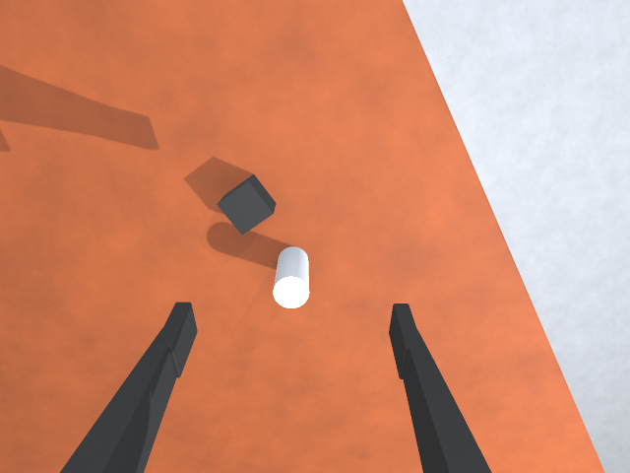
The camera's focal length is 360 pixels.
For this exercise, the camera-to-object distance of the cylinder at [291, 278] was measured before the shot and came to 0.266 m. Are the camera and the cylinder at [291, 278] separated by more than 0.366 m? Nope
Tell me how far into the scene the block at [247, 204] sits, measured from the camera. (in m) 0.274
